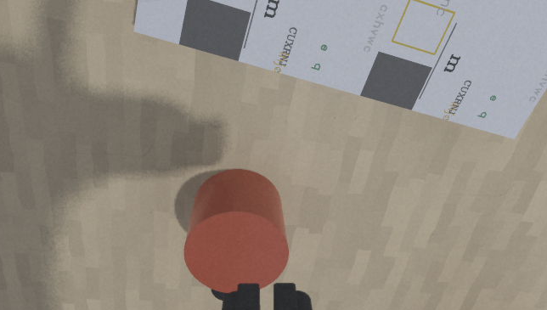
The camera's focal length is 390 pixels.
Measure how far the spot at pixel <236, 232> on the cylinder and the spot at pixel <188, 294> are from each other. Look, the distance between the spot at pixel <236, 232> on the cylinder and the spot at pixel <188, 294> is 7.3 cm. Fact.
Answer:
7.3 cm
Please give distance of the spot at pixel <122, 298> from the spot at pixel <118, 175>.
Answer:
6.9 cm
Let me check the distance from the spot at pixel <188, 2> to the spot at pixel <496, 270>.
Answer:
18.4 cm
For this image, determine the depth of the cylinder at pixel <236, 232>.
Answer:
13.3 cm
